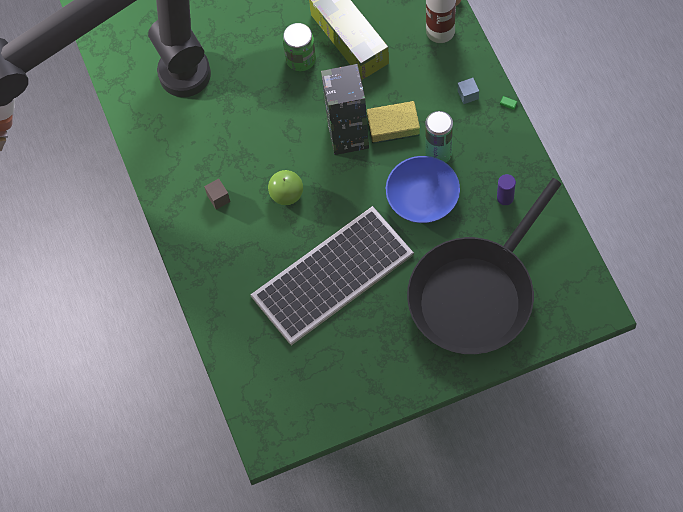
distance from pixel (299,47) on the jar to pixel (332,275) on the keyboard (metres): 0.5
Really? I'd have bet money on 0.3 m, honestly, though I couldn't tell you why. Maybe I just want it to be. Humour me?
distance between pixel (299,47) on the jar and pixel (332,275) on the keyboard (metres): 0.5
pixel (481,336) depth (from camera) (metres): 3
